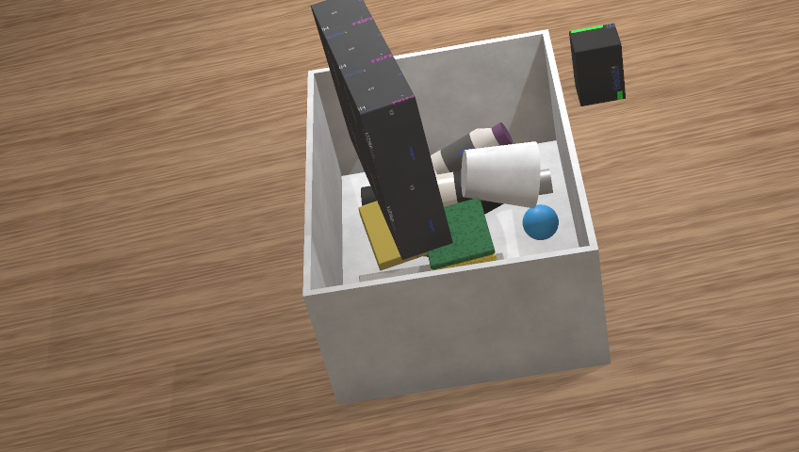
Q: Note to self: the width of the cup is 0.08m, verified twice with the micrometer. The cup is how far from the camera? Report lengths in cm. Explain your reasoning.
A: True size ≈ 8.0 cm, as given
Opposite edges: (462, 171), (539, 175)
Apparent size = √((539 - 462)² + (175 - 171)²) = 77 px
Focal length ≈ 1310 px
Depth = focal length · true size / apparent size = 1310 · 8.0 / 77 = 136.1 cm
